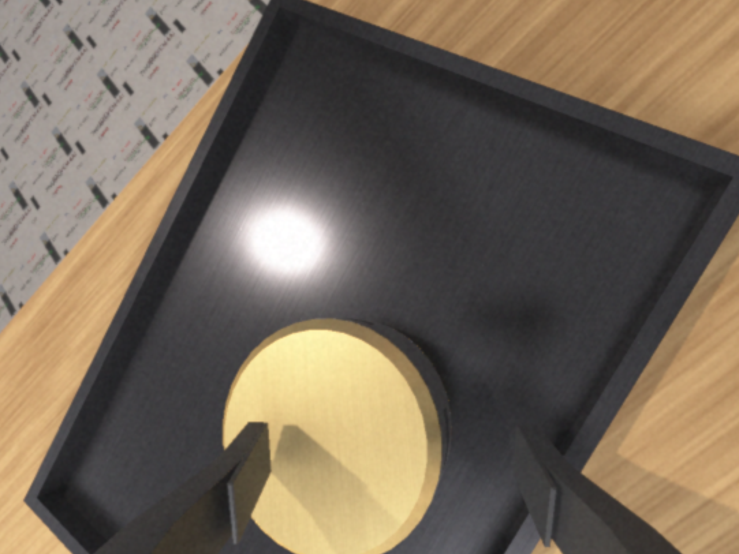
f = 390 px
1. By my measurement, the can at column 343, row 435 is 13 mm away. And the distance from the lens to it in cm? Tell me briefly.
That 13 mm doesn't fit this picture. I'd estimate 13.3 centimeters.
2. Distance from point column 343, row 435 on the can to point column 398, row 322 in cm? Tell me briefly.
Close to 5.3 centimeters.
